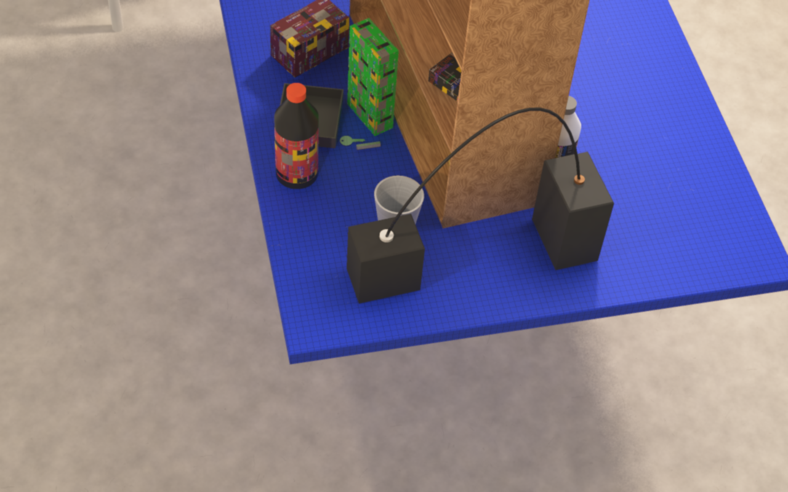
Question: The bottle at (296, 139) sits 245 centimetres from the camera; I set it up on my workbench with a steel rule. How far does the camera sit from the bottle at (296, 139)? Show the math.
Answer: Depth ≈ 245.0 cm, as given
There's nothing to calculate: the depth is 245.0 cm.
